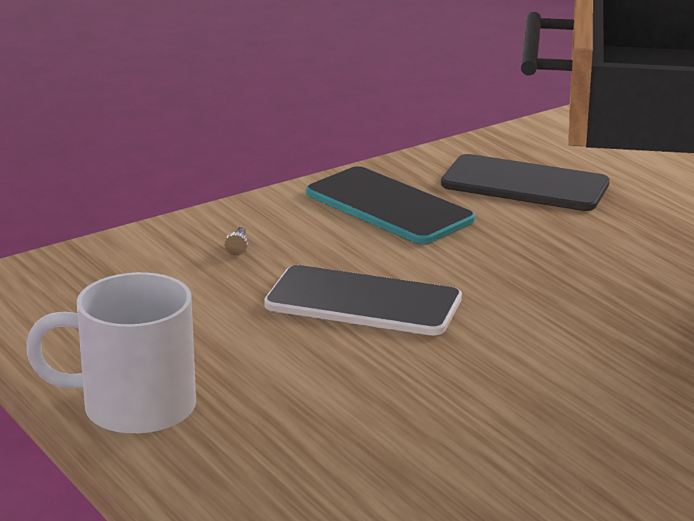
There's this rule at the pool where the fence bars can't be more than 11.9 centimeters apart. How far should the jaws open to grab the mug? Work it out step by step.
Distance ≈ 114.1 cm
Edge pixels: (28, 357), (193, 350)
Apparent span = √((193 − 28)² + (357 − 350)²) = 165 px
Focal length ≈ 1670 px
Actual span = distance × apparent span / focal length = 114.1 × 165 / 1670 = 11.3 cm
